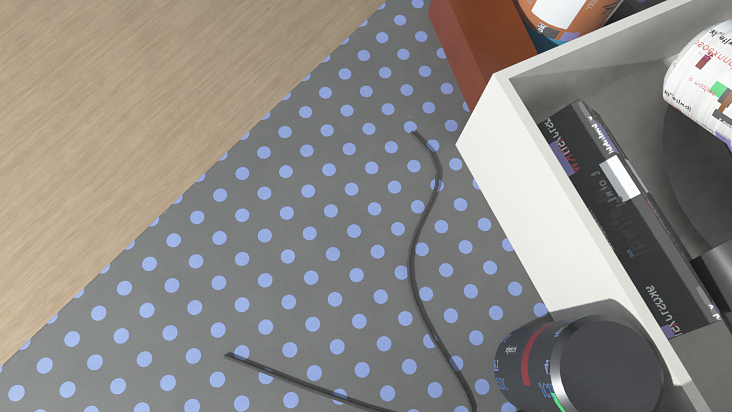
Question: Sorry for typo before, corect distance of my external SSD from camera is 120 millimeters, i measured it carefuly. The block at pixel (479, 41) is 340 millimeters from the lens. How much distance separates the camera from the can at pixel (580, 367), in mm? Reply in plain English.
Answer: The depth at the can at pixel (580, 367) is 232 millimeters.

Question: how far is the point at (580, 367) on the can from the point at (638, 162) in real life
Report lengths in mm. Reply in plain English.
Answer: As the crow flies, the point at (580, 367) on the can to the point at (638, 162) is 191 millimeters.

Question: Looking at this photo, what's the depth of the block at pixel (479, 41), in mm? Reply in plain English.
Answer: Seen from the camera, the block at pixel (479, 41) lies at a depth of 340 millimeters.

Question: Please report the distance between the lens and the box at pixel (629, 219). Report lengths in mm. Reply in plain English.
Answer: The box at pixel (629, 219) sits 278 millimeters from the camera.

